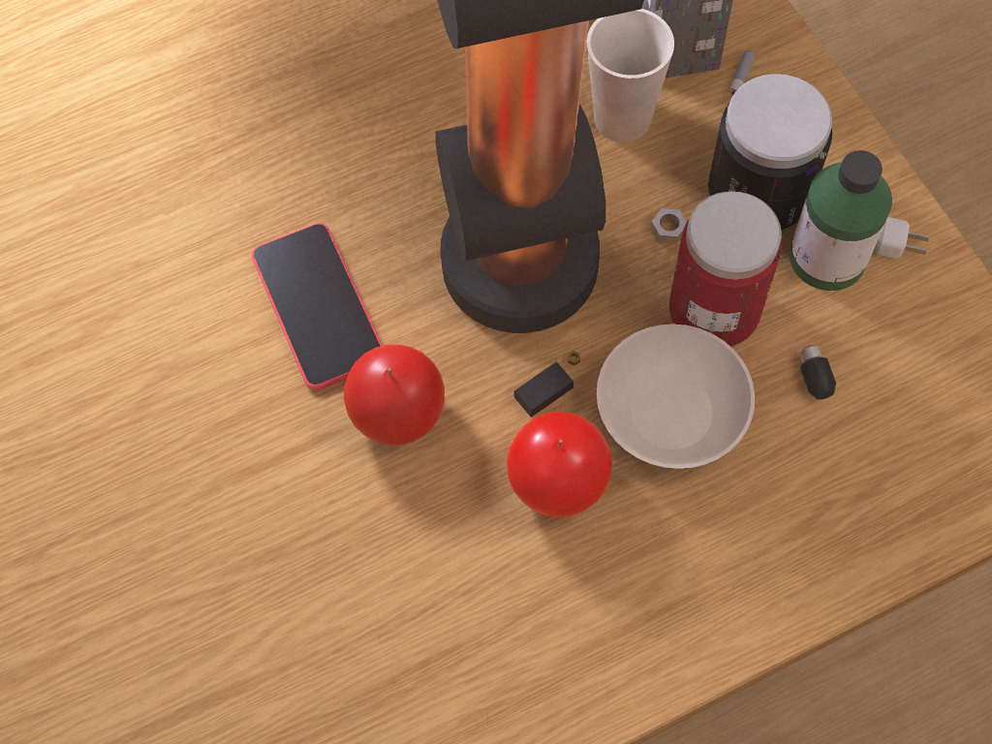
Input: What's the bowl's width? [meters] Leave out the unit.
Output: 0.12
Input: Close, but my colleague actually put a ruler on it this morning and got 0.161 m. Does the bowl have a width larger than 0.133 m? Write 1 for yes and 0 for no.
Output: 1
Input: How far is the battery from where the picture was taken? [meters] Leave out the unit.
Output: 1.713
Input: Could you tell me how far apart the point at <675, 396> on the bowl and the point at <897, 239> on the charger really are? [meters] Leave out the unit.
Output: 0.303
